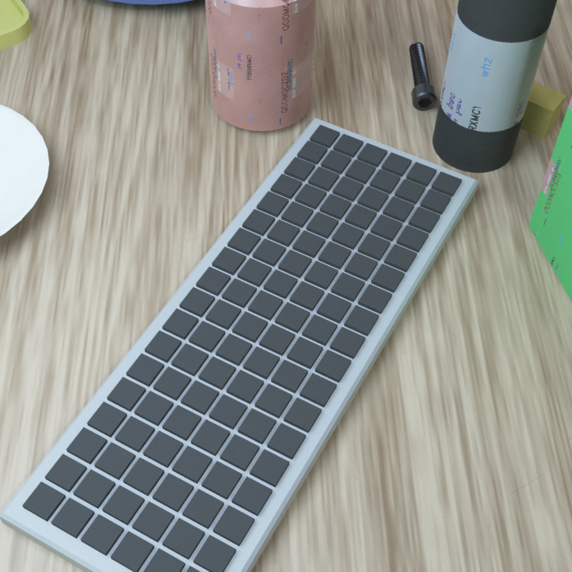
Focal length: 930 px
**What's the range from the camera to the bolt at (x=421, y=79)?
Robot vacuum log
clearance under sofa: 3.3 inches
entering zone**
roughly 27.9 inches

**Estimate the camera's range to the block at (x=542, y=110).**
roughly 26.6 inches

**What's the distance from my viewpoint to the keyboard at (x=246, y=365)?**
roughly 21.5 inches

